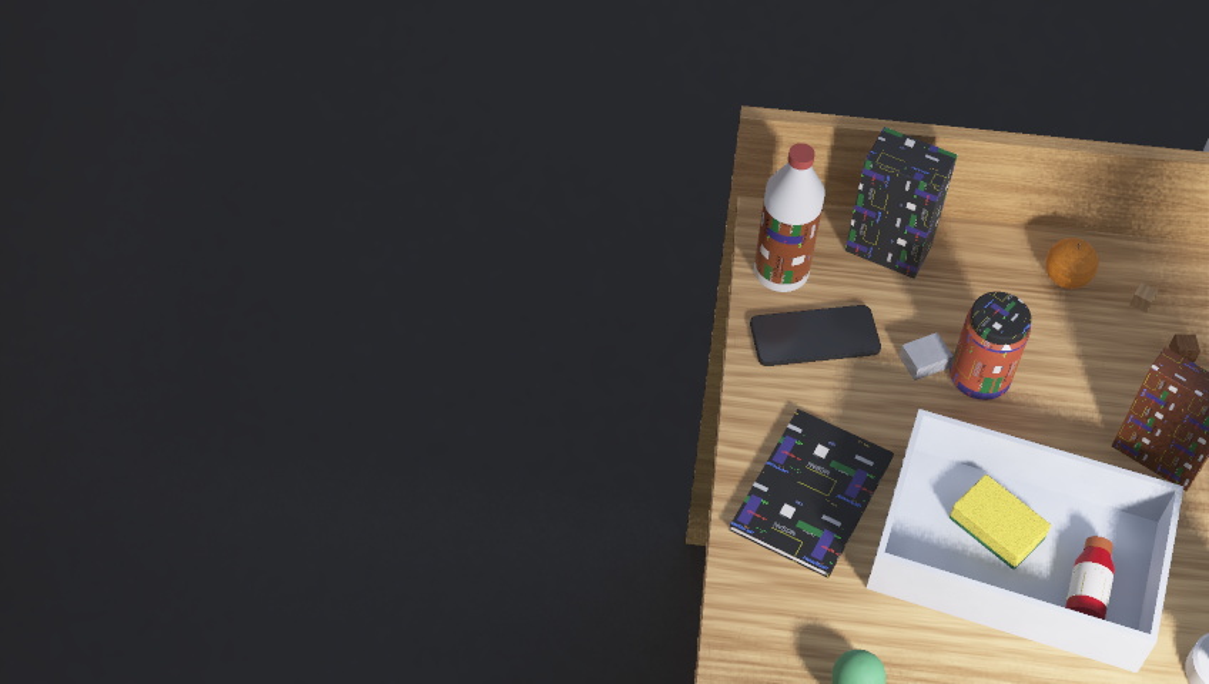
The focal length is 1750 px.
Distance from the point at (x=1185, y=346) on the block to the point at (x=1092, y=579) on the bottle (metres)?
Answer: Estimated: 0.37 m.
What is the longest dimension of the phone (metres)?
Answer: 0.15 m.
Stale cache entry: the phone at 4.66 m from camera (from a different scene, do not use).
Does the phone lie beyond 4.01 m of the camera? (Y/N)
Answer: N.
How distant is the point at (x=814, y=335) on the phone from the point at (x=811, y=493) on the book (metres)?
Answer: Straight line: 0.22 m.
